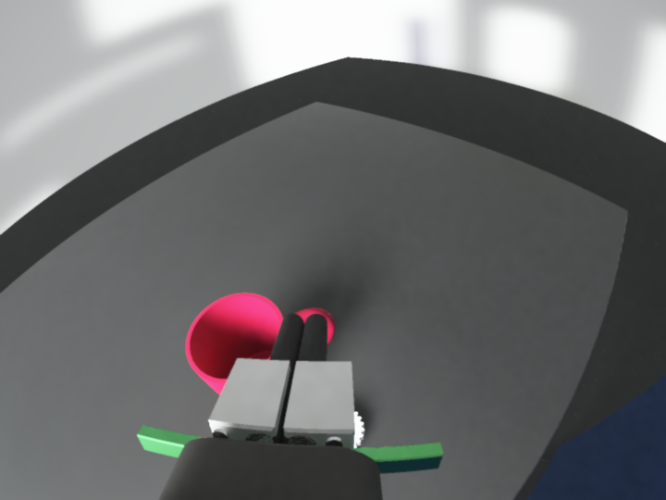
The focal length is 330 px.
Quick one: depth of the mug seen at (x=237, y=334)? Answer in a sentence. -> It's 0.265 meters away.
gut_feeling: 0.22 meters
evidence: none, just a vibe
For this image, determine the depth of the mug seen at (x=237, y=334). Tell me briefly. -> About 0.265 meters from the camera.
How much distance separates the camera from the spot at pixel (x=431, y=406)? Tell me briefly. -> Roughly 0.238 meters.
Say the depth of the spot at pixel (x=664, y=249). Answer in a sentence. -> It's about 1.268 meters away.
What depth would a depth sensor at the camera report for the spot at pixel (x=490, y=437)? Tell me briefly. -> Roughly 0.209 meters from the viewpoint.
